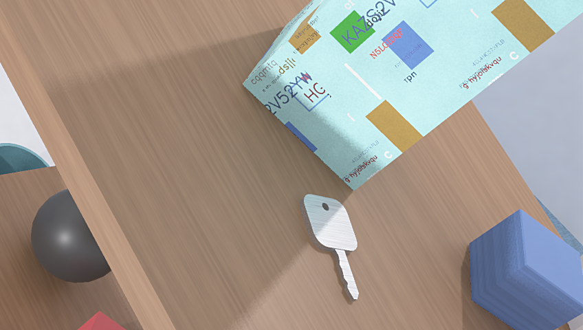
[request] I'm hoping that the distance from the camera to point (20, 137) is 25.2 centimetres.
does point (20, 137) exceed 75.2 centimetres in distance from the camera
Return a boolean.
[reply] true
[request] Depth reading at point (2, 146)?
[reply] 91.9 centimetres
